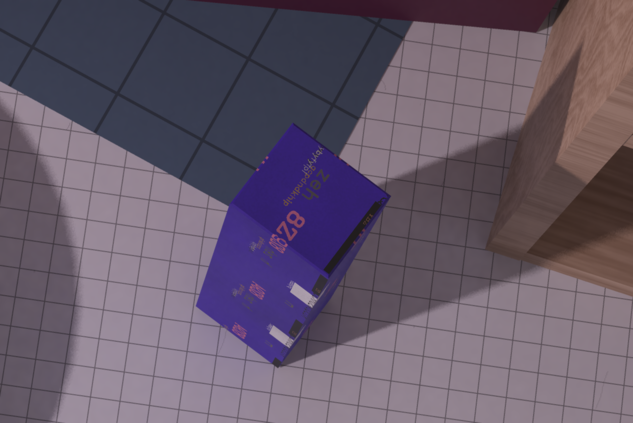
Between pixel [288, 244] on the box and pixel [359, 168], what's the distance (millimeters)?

216 mm.

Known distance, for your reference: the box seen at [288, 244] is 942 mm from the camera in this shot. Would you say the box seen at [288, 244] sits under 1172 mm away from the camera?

Yes.

